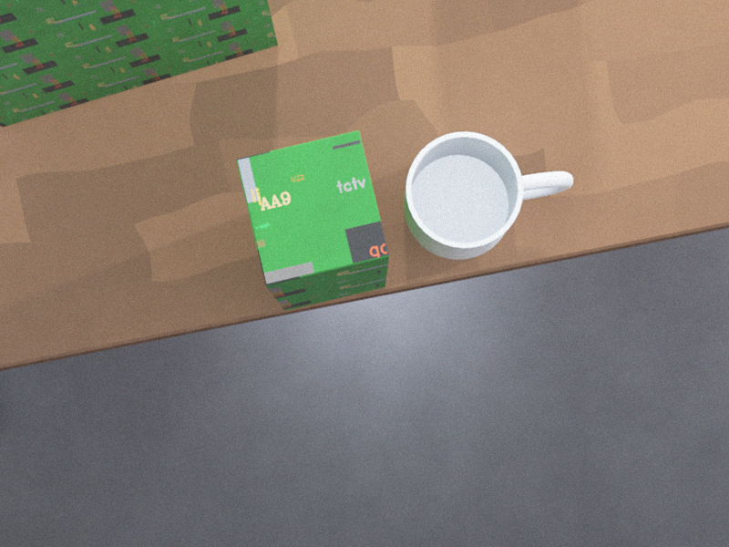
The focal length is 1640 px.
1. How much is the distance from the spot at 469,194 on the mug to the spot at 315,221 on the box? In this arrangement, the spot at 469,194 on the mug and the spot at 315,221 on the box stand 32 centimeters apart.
Straight-line distance, the spot at 469,194 on the mug to the spot at 315,221 on the box: 32 centimeters.
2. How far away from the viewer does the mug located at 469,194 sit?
The z-distance from the camera to the mug located at 469,194 is 152.4 centimeters.
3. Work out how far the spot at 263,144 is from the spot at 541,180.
Measured point to point, the spot at 263,144 and the spot at 541,180 are 27 centimeters apart.
